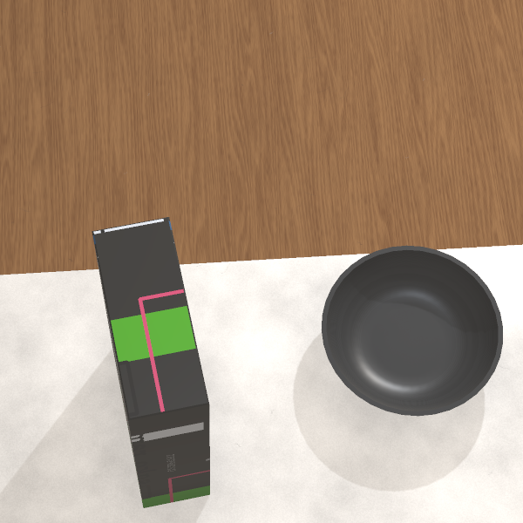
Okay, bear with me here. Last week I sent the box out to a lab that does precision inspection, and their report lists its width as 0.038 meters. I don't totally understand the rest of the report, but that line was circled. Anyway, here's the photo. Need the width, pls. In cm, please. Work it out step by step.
True span = 3.8 cm (as stated)
There's nothing to calculate: the width is 3.8 cm.
